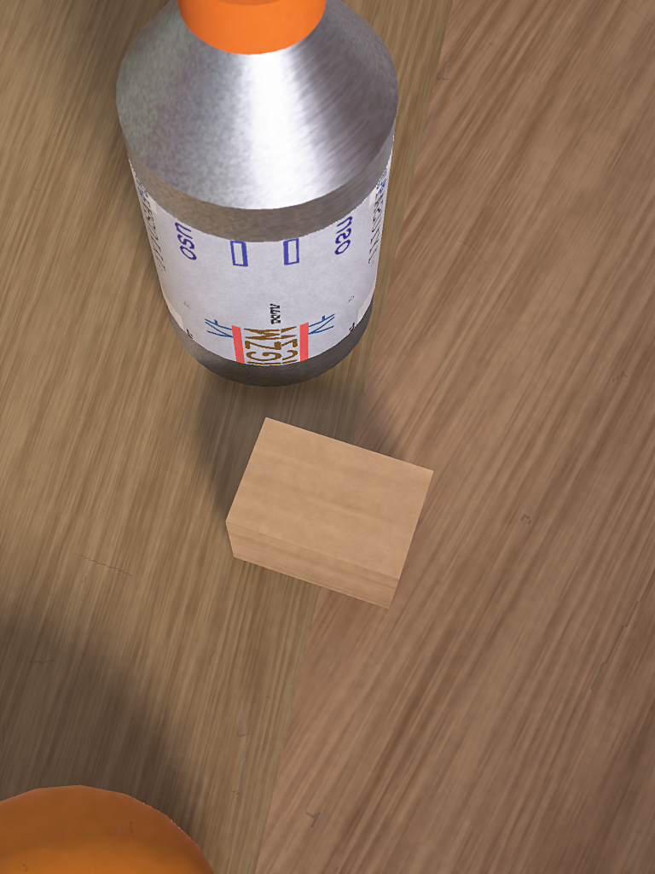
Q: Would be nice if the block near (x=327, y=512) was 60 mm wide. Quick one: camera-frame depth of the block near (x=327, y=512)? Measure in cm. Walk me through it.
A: Real size ≈ 4.5 cm
Edge pixels: (241, 483), (411, 540)
Size in pixels = √((411 − 241)² + (540 − 483)²) = 179 px
Focal length ≈ 1060 px
Depth = focal length × real size / size in pixels = 1060 × 4.5 / 179 = 26.6 cm
